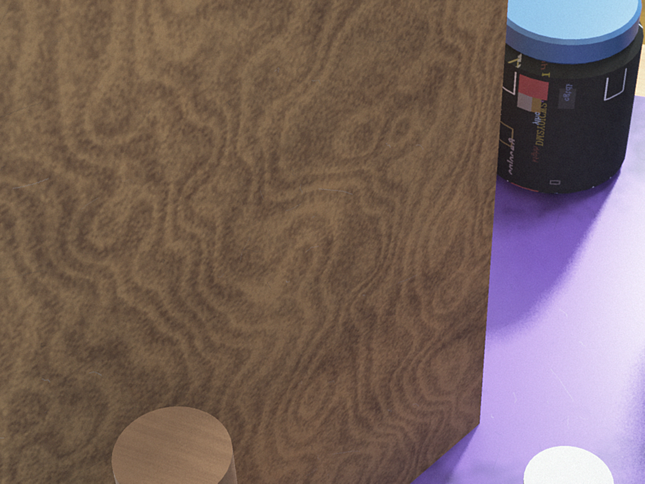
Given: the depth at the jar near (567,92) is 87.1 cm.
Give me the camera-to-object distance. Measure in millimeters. 871
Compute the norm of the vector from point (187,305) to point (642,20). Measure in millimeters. 2145
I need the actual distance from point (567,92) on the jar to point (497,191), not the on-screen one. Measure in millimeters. 101
